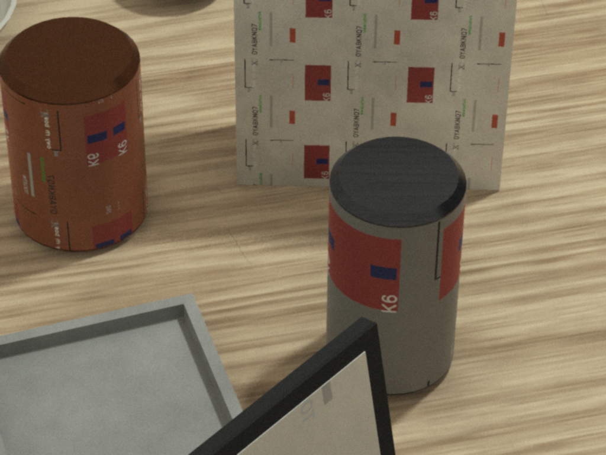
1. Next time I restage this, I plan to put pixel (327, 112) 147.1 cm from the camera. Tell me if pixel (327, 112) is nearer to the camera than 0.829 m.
No.
